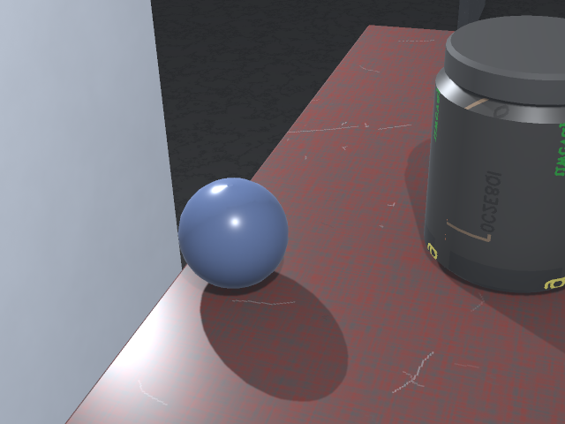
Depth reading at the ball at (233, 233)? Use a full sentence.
Measured from the camera, the ball at (233, 233) is 0.37 m away.
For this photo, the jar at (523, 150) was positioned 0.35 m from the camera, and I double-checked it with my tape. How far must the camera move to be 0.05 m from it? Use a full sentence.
It works out to 0.3 m.
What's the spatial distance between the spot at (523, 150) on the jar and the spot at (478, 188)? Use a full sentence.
Going straight from the spot at (523, 150) on the jar to the spot at (478, 188) covers 0.03 m.
